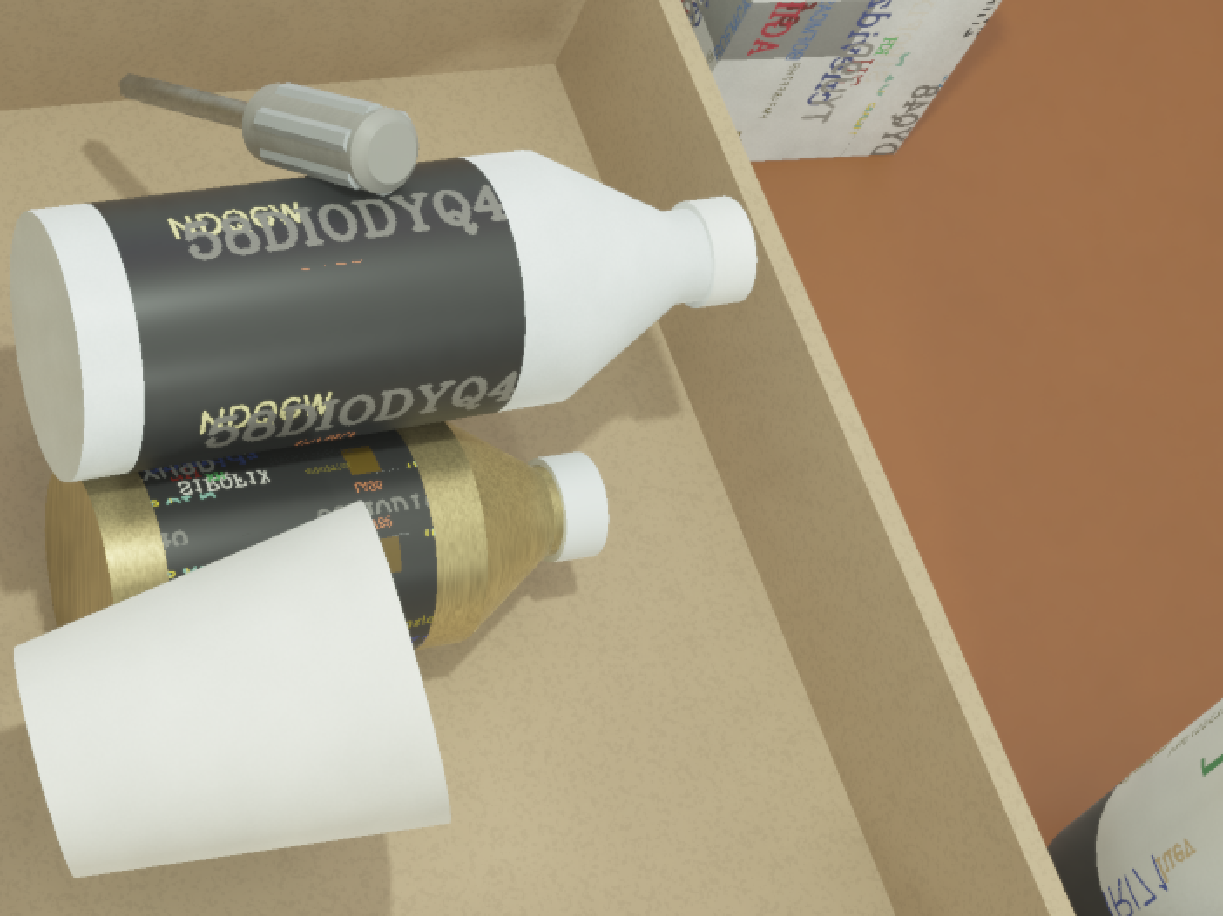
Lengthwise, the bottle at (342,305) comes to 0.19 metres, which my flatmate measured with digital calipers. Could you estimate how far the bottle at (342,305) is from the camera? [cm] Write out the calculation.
Real size ≈ 19.0 cm (given)
Endpoints: (16, 351), (753, 236)
Size in the image = √((753 - 16)² + (351 - 236)²) = 746 px
Focal length ≈ 2610 px
Depth = focal length · real size / size in the image = 2610 · 19.0 / 746 = 66.5 cm
